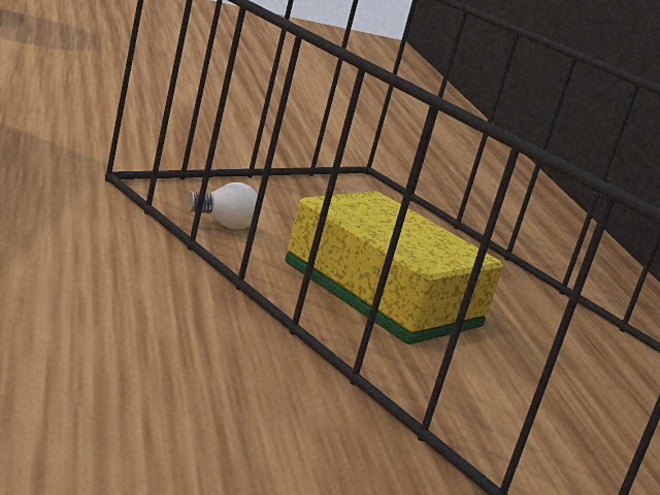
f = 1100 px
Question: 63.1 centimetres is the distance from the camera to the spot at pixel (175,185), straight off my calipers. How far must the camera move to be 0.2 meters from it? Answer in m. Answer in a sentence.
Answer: Going by the figure you gave, it's 0.431 meters.

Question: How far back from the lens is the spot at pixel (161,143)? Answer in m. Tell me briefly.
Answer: Depth: 0.566 meters.

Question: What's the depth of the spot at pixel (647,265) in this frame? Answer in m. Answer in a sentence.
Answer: The depth is 0.58 meters.

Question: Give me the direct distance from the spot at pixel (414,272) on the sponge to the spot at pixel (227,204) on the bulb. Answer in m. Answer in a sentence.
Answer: I get 0.121 meters.

